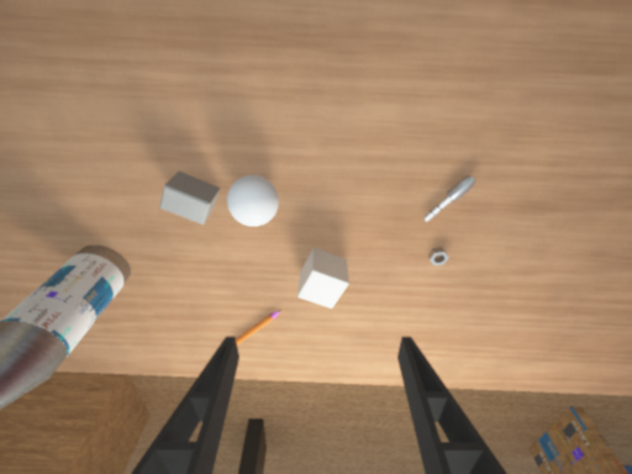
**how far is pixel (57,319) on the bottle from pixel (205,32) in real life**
9.8 inches

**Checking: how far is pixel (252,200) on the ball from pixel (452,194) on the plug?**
6.7 inches

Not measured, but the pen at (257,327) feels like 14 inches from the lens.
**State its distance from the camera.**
14.6 inches

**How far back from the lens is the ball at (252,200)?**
9.4 inches

